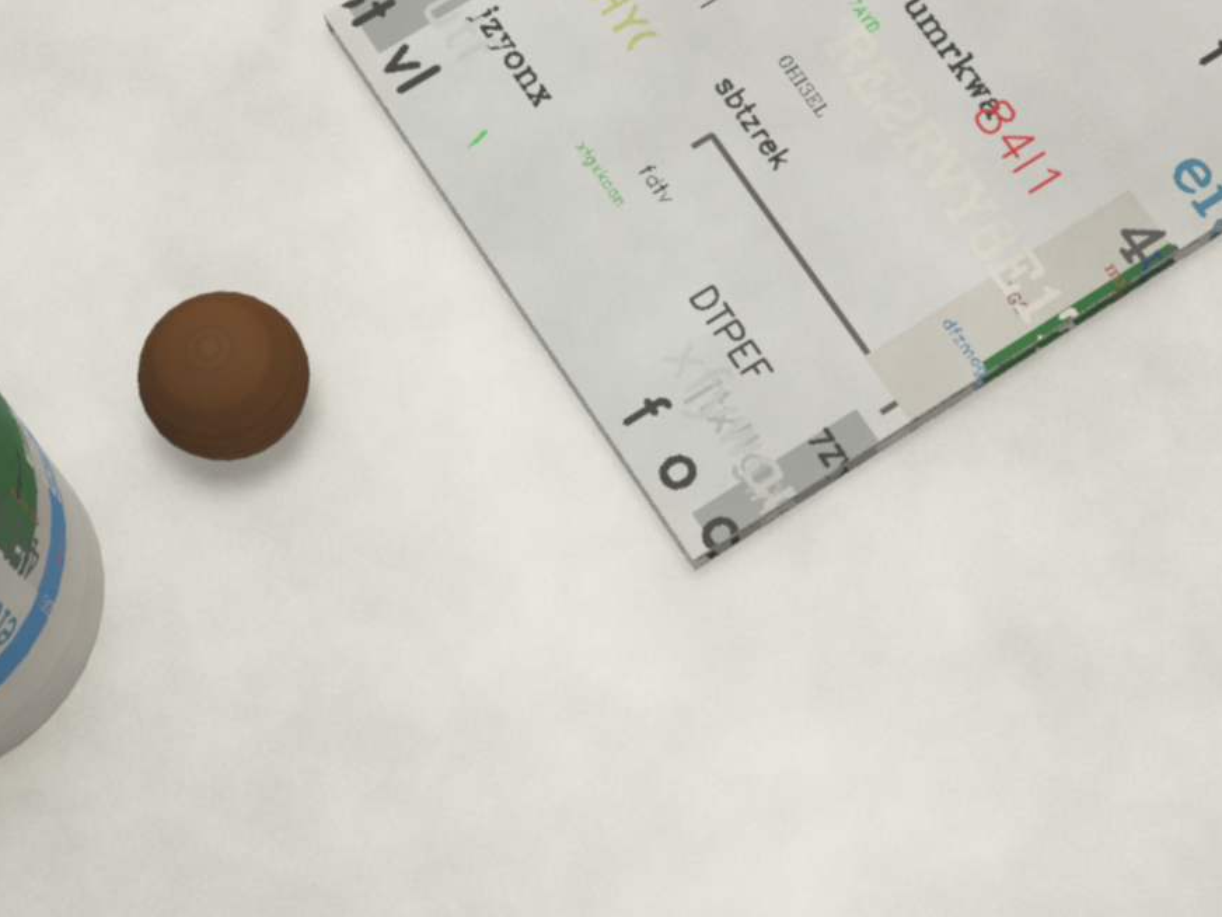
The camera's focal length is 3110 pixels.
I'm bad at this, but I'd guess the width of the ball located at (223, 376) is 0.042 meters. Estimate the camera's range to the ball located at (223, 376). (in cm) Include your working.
True size ≈ 3.9 cm
Edges: (138, 376), (309, 376)
Size in the image = 309 − 138 = 171 px
Distance = focal length × true size / size in the image = 3110 × 3.9 / 171 = 70.9 cm
